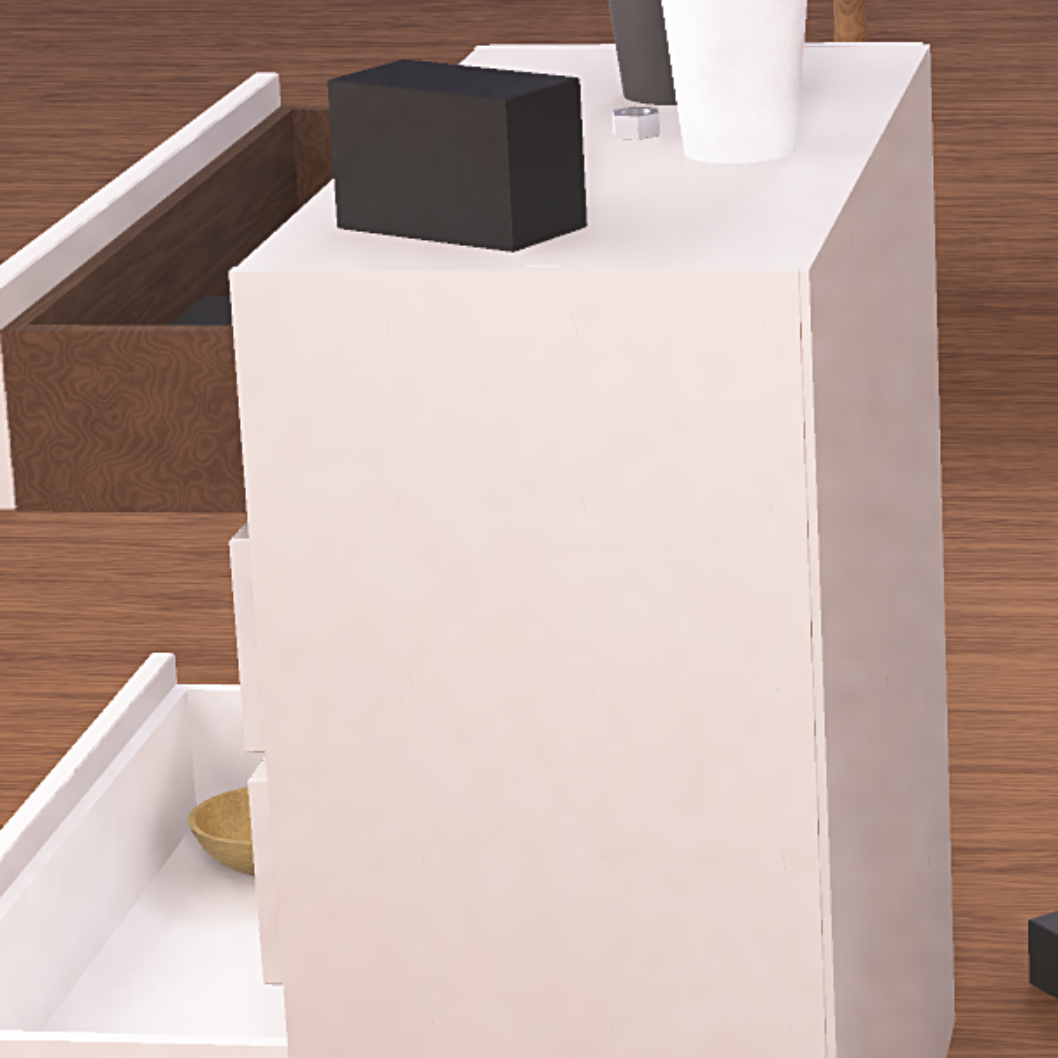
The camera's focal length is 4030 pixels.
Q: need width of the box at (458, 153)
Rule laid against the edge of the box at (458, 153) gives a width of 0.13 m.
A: 0.13 m
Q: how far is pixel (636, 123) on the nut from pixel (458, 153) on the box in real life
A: 0.26 m
